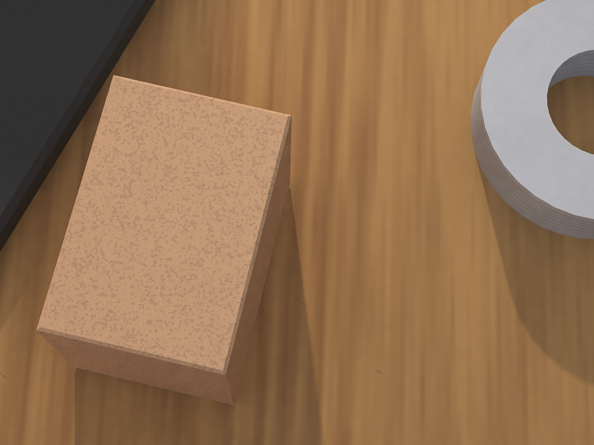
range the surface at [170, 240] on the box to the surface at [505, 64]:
0.114 m
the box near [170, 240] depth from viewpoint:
0.283 m
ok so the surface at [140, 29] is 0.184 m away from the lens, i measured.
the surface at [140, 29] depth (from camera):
0.184 m
